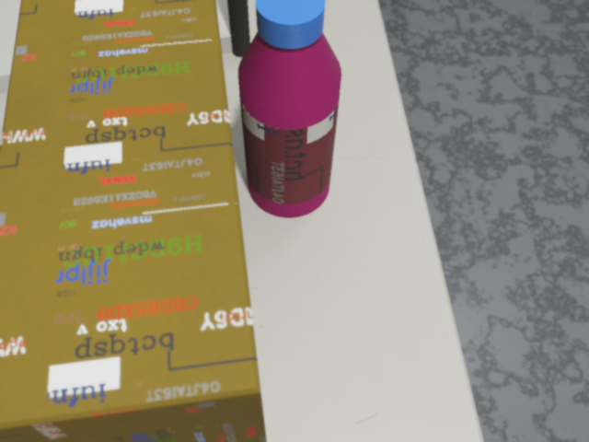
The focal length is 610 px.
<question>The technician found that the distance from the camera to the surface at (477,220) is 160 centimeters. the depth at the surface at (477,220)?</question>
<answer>160 centimeters</answer>
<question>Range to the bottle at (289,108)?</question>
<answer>34.4 centimeters</answer>
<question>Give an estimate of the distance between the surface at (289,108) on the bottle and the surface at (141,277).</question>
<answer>20.8 centimeters</answer>
